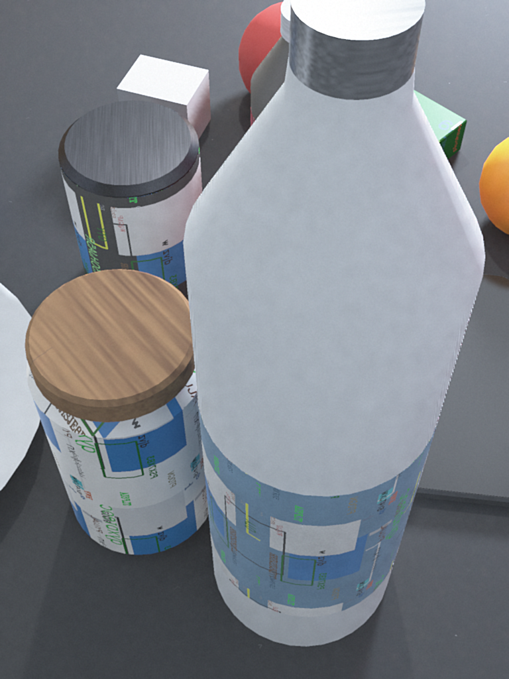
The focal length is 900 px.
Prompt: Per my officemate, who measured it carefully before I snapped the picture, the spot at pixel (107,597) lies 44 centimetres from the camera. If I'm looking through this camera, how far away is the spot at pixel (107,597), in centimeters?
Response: 44 centimetres

